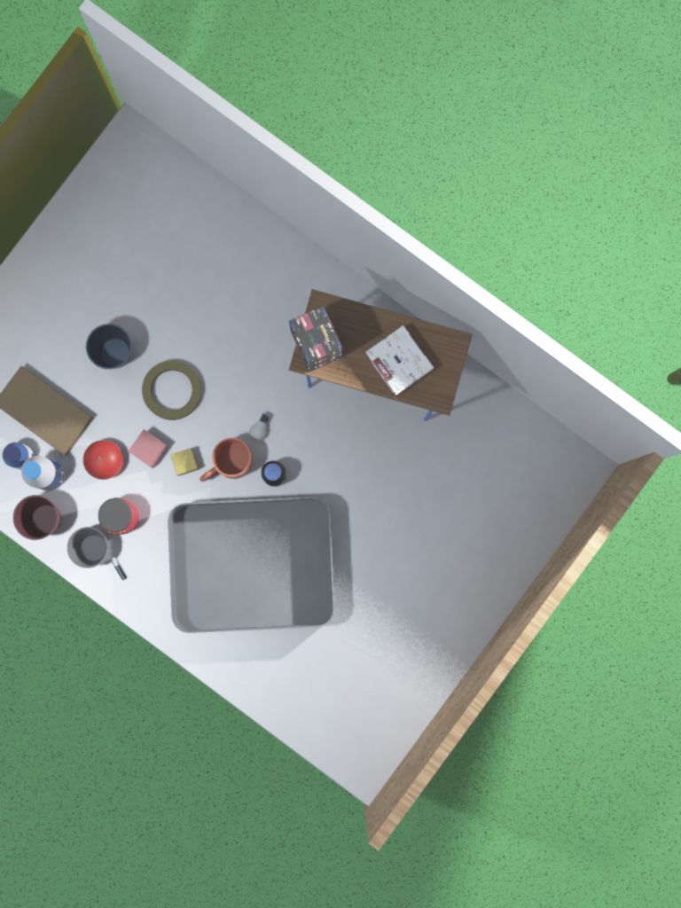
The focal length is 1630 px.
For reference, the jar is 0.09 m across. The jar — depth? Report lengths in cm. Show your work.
Physical size = 9.0 cm (as stated)
Endpoints: (97, 516), (138, 516)
Apparent size = 138 - 97 = 41 px
Depth = focal length · physical size / apparent size = 1630 · 9.0 / 41 = 357.8 cm
